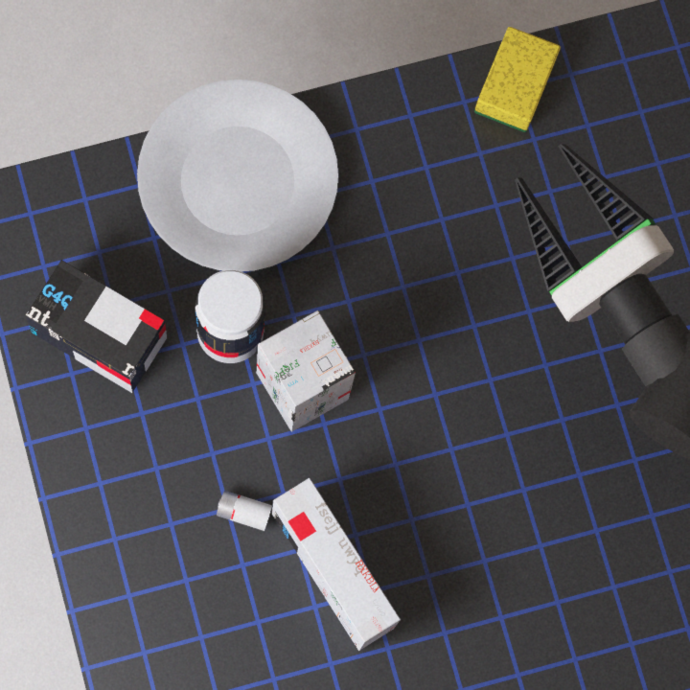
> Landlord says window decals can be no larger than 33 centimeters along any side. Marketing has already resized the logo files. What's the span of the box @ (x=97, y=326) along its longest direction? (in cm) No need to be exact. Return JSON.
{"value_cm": 13}
